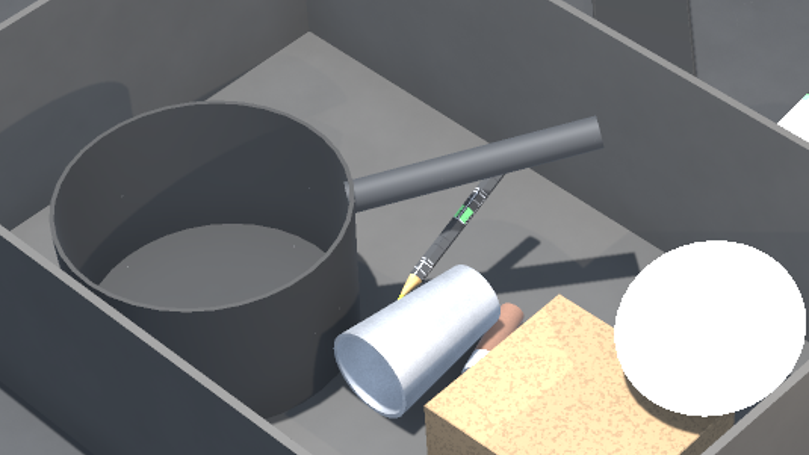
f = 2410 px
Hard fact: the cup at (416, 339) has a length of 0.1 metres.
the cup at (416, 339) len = 0.1 metres.
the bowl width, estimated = 0.1 metres.
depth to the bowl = 1.3 metres.
